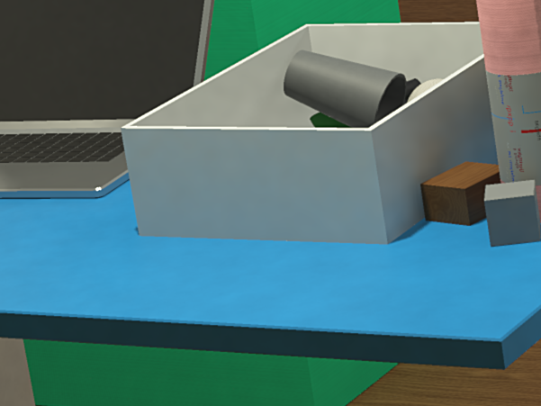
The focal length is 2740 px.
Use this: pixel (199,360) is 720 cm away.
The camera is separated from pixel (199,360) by 720 cm.
